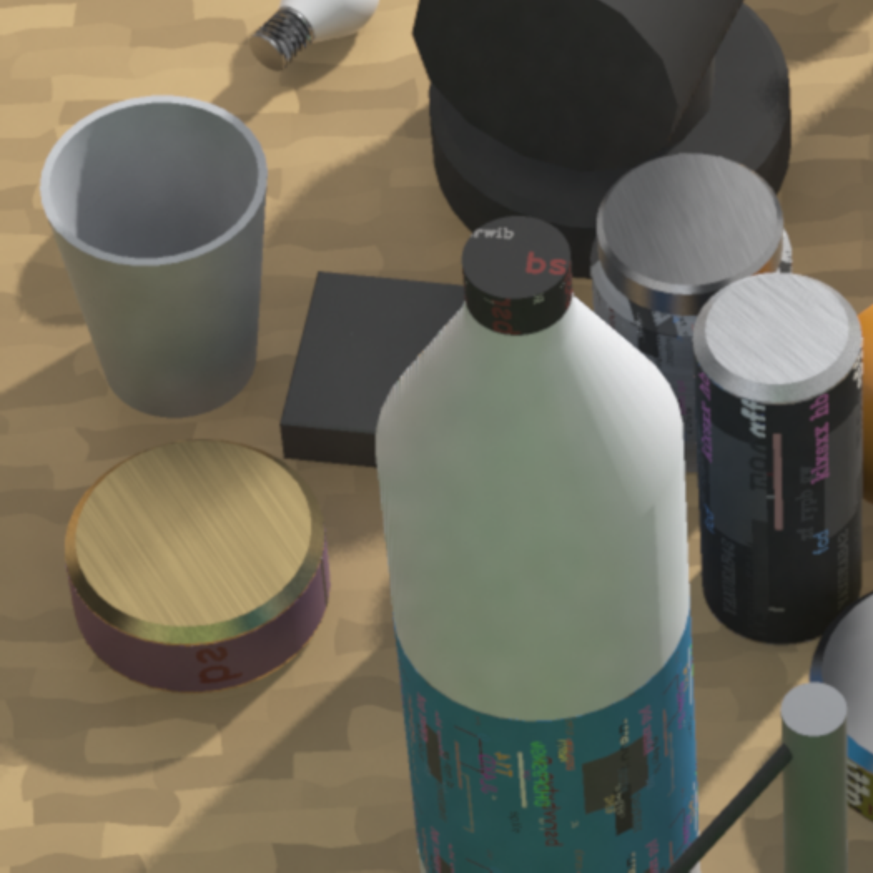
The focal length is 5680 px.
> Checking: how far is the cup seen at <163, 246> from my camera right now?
about 1.94m
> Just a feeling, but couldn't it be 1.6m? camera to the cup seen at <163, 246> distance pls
about 1.94m
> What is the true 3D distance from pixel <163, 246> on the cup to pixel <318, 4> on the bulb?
about 0.12m
